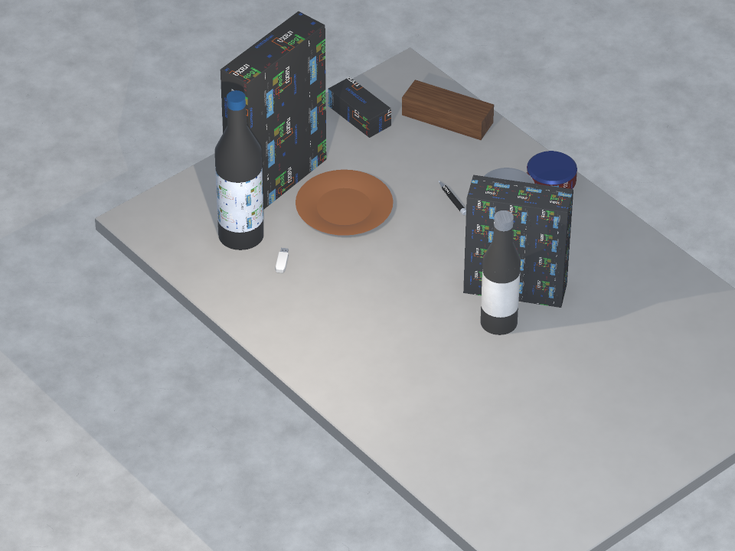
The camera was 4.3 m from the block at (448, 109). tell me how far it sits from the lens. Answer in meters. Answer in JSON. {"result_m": 4.3}
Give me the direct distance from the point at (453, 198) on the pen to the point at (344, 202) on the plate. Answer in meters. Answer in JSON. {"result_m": 0.16}
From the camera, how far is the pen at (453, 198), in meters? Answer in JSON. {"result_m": 4.2}
